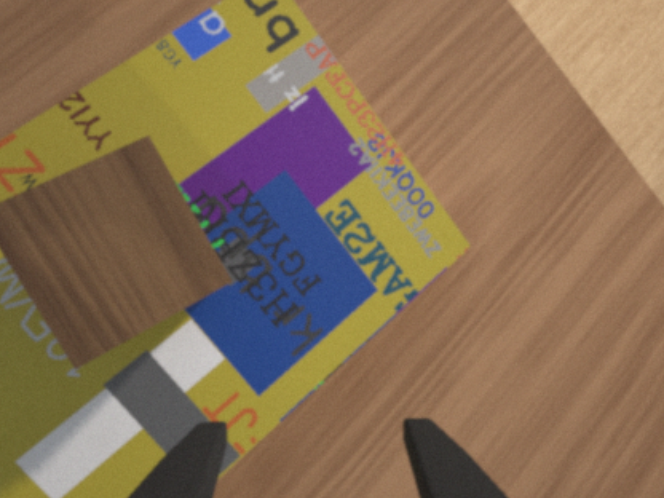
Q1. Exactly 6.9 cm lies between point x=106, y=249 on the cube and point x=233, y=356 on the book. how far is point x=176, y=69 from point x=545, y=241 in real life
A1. 19.1 cm

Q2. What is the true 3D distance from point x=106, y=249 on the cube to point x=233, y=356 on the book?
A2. 6.9 cm

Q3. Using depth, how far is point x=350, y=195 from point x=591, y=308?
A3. 15.2 cm

